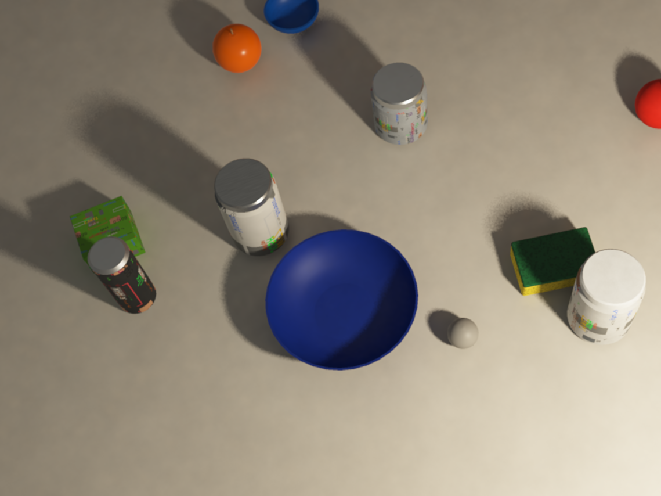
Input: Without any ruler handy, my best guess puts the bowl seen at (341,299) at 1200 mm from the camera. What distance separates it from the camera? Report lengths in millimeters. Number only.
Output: 1276
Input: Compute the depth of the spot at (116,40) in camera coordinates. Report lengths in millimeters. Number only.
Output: 1526
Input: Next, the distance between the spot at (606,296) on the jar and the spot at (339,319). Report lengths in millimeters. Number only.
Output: 347
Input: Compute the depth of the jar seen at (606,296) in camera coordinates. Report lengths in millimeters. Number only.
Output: 1109
